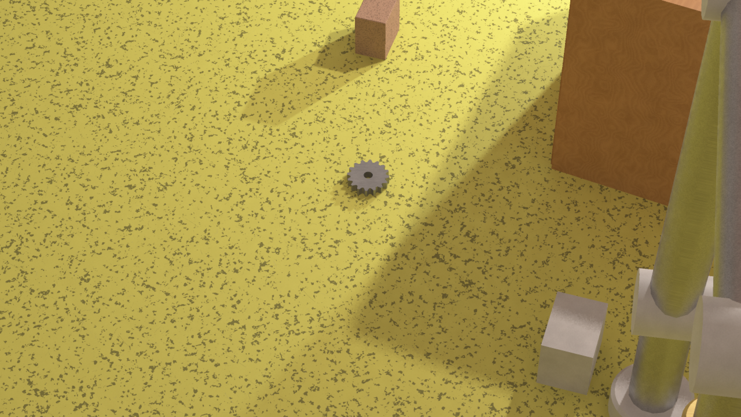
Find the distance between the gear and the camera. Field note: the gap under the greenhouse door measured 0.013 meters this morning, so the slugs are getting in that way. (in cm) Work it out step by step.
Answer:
Physical size ≈ 5.1 cm
Endpoints: (347, 178), (389, 178)
Size in pixels = 389 − 347 = 42 px
Focal length ≈ 1700 px
Depth = focal length × physical size / size in pixels = 1700 × 5.1 / 42 = 206.4 cm
